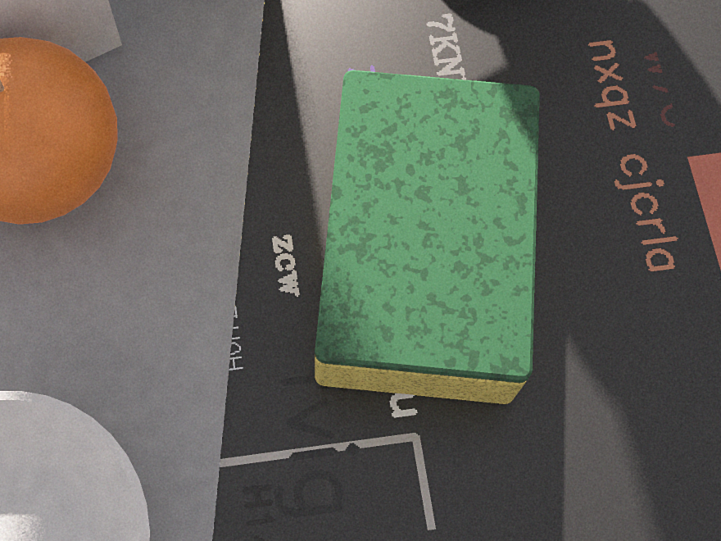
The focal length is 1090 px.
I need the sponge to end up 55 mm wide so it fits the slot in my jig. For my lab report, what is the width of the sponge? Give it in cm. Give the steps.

Distance from the camera ~ 35.7 cm
Opposite edges: (327, 227), (535, 246)
Apparent size = sqrt((535 - 327)**2 + (246 - 227)**2) = 209 px
Actual size = distance from the camera * apparent size / focal length = 35.7 * 209 / 1090 = 6.8 cm
